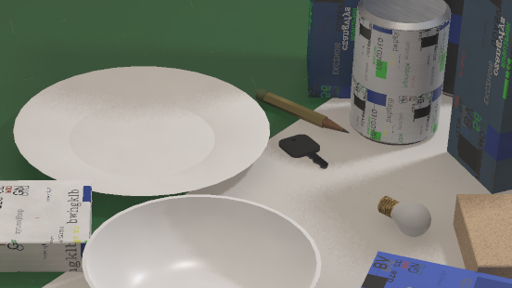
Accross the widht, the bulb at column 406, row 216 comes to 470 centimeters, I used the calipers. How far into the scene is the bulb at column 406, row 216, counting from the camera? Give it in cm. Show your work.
470 centimeters can't be right, so I'll go by the picture.
True span ~ 2.0 cm
Opposite edges: (396, 223), (414, 203)
Apparent span = sqrt((414 - 396)**2 + (223 - 203)**2) = 27 px
Focal length ~ 1600 px
Depth = focal length * true span / apparent span = 1600 * 2.0 / 27 = 118.5 cm
